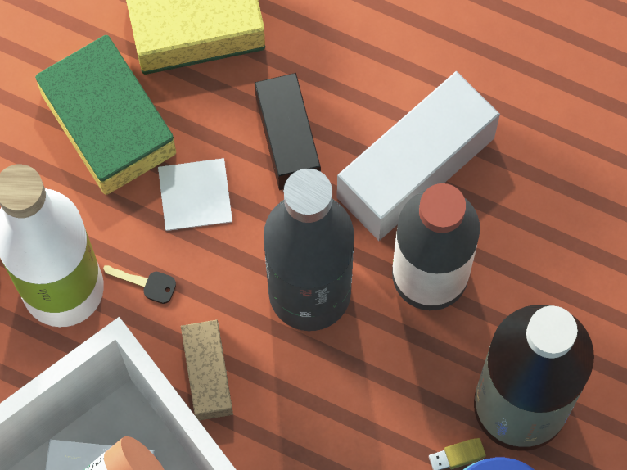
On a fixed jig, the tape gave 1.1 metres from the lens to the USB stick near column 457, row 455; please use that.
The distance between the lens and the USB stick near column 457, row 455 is 1.1 metres.
